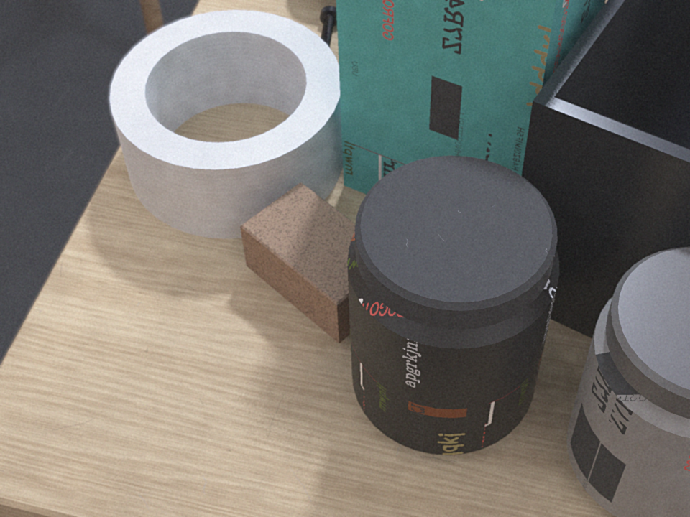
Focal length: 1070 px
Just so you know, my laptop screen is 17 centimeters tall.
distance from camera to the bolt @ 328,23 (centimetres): 59
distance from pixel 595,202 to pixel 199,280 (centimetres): 19
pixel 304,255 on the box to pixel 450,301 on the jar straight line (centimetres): 12
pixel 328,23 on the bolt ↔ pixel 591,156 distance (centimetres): 24
